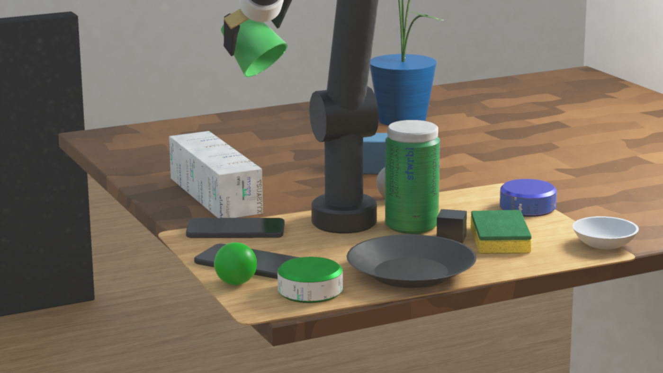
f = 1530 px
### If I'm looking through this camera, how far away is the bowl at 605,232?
Roughly 2.2 meters.

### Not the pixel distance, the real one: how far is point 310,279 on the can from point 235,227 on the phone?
Approximately 0.29 meters.

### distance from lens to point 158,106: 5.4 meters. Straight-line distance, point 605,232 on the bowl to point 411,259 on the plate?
0.3 meters

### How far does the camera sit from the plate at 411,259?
2.13 meters.

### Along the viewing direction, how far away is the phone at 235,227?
2.24 meters.

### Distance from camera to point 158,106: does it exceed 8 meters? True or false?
false

